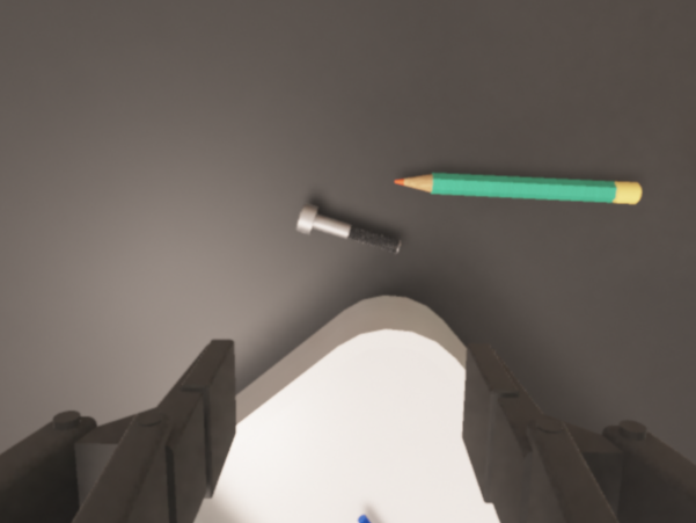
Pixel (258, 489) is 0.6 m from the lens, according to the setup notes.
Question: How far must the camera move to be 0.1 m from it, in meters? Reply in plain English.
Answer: It works out to 0.5 m.

